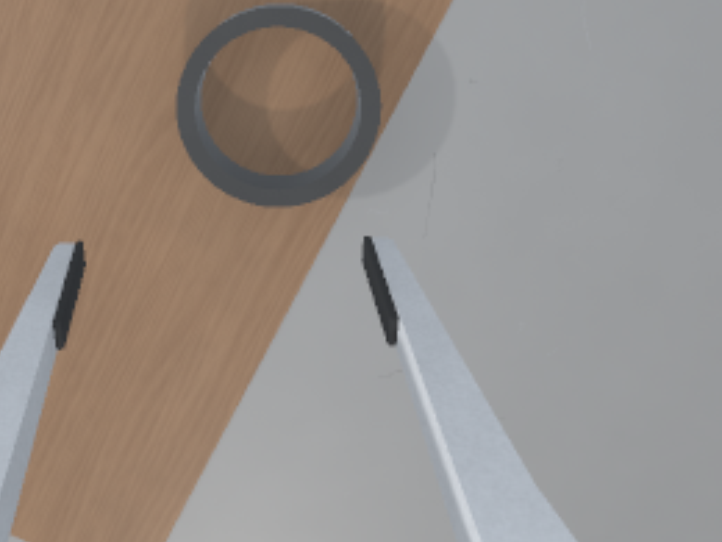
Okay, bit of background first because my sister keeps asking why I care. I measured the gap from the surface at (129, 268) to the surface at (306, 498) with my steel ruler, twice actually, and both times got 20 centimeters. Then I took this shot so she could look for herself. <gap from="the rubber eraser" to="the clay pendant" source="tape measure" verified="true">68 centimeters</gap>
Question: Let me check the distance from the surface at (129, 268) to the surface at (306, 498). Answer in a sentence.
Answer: It comes to 20 centimeters.

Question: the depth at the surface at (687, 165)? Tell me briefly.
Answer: 46.9 centimeters from the camera.

